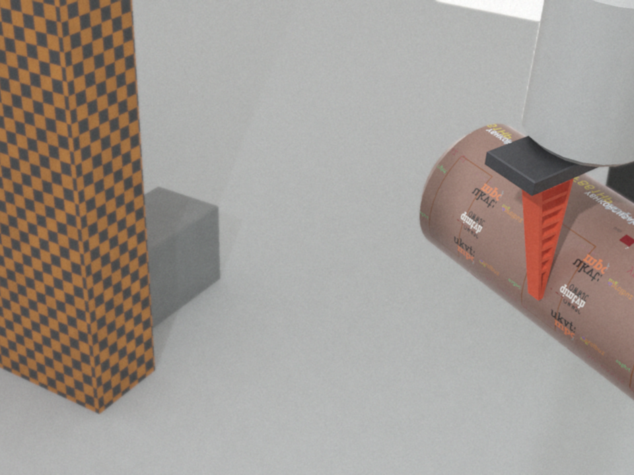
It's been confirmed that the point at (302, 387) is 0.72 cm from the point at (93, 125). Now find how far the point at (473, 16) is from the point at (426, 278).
About 2.09 m
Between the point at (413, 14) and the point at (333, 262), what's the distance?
About 2.02 m
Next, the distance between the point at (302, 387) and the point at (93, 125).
I think there's been a mix-up: it looks like 0.72 m, not 0.72 cm.
